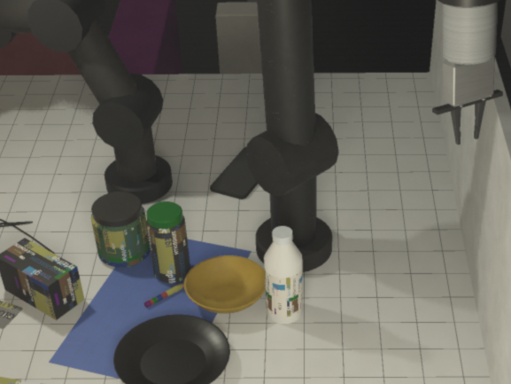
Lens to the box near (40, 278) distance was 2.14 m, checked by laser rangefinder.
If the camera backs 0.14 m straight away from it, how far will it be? 2.28 m
